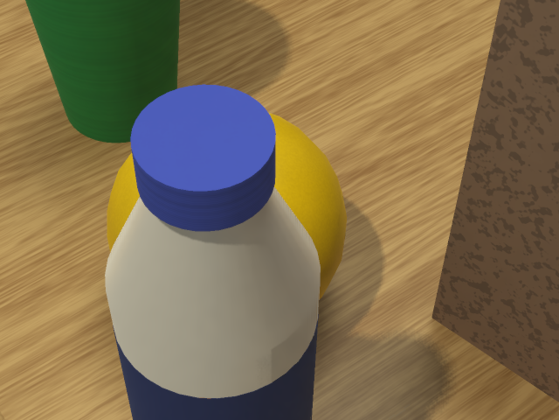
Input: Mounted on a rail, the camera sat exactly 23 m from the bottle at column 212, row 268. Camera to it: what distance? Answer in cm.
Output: That 23 m doesn't fit this picture. I'd estimate 22.7 cm.
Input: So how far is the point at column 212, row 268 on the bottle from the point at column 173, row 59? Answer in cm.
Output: 20.1 cm
